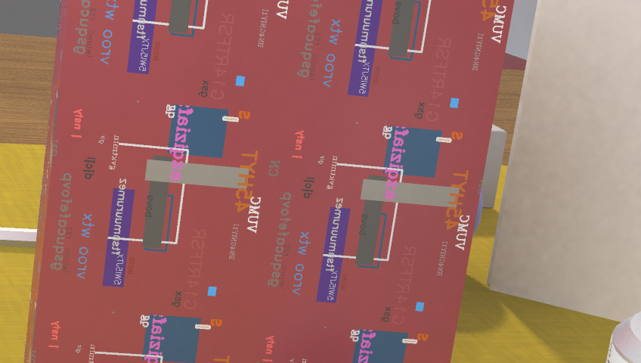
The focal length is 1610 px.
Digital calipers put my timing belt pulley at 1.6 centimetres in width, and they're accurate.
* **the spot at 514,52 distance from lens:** 601.3 centimetres.
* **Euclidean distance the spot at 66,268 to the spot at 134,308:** 3 centimetres.
